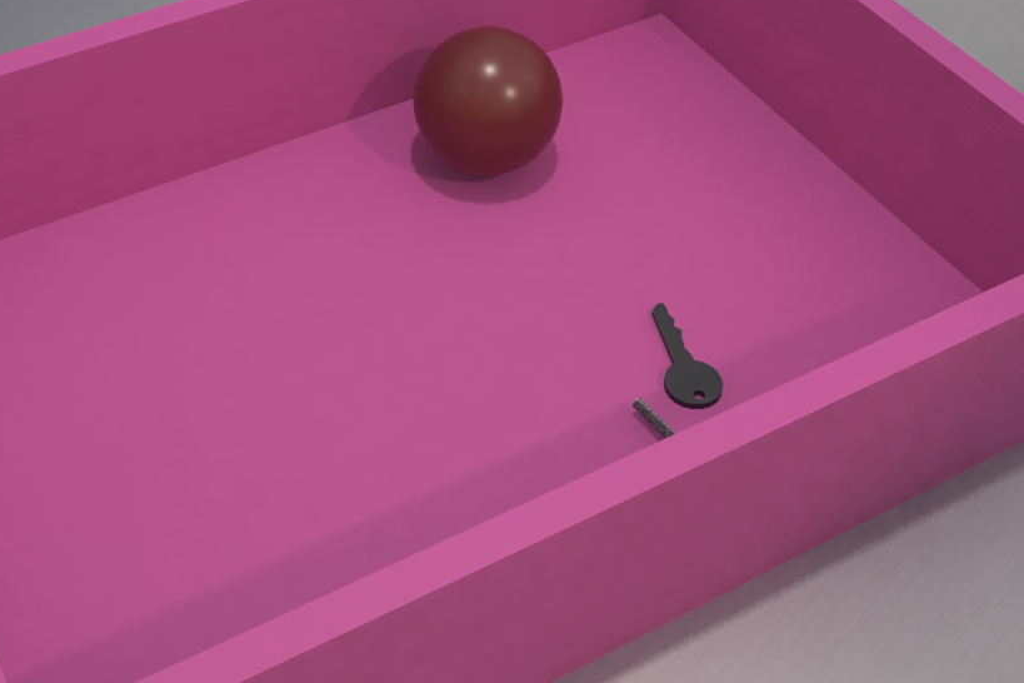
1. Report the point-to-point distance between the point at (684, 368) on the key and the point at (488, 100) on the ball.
11.9 cm
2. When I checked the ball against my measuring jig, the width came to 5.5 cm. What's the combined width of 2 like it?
11 cm
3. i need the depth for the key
51.6 cm
